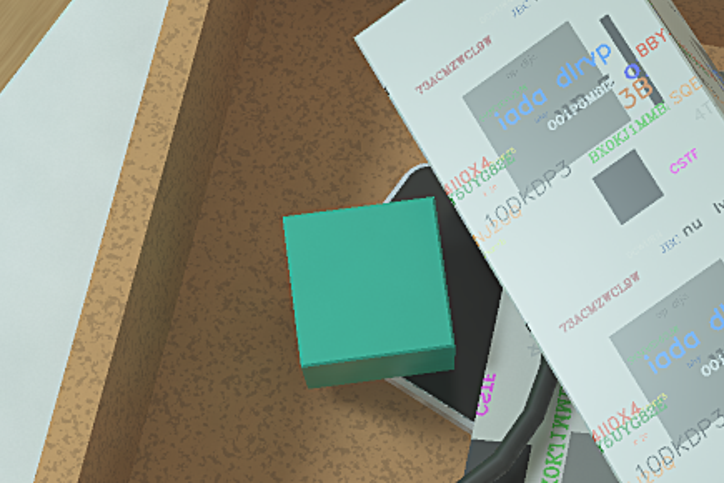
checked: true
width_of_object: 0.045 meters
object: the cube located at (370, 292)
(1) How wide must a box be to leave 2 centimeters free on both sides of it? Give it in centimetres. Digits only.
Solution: 8.5
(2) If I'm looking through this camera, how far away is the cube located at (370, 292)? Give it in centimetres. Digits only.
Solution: 85.2
